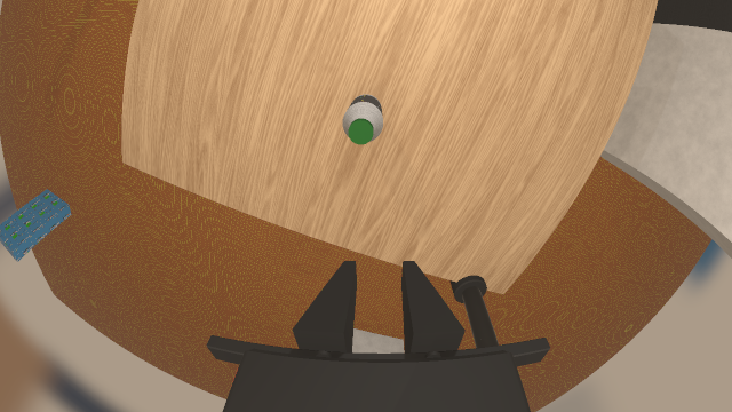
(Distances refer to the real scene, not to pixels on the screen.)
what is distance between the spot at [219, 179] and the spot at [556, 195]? approximately 762 millimeters
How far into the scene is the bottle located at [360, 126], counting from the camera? approximately 314 millimeters
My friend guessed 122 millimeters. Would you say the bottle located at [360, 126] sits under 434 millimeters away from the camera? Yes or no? yes
